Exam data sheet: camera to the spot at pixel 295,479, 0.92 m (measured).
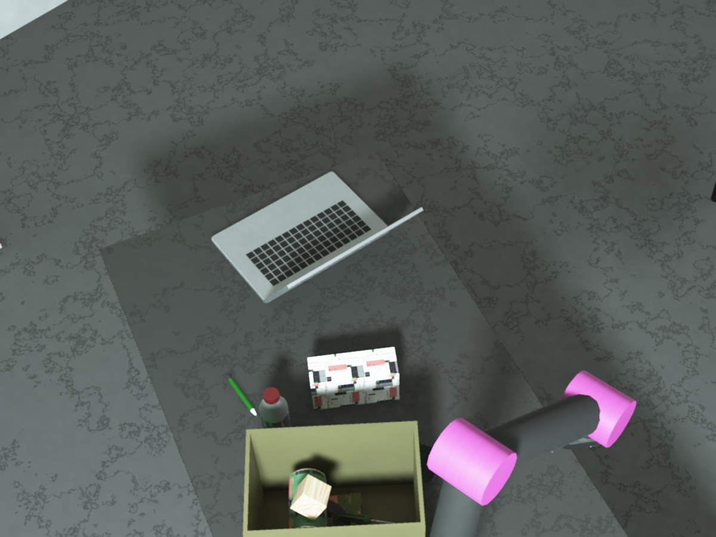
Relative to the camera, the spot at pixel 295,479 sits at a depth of 0.92 m.
